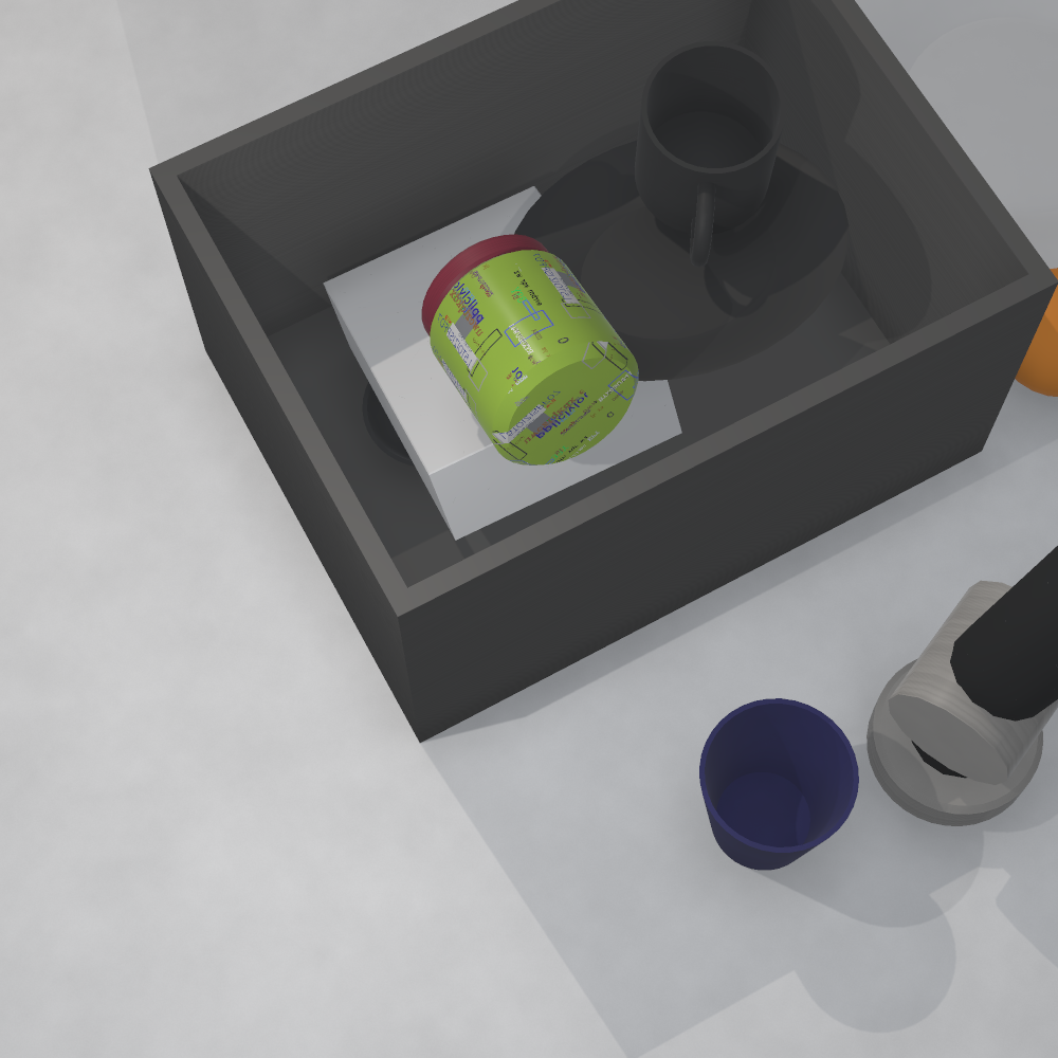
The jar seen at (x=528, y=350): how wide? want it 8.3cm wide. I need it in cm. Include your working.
Depth ≈ 115.1 cm
Edge pixels: (460, 393), (594, 304)
Size in pixels = √((594 − 460)² + (393 − 304)²) = 161 px
Focal length ≈ 2170 px
Physical size = depth × size in pixels / focal length = 115.1 × 161 / 2170 = 8.5 cm
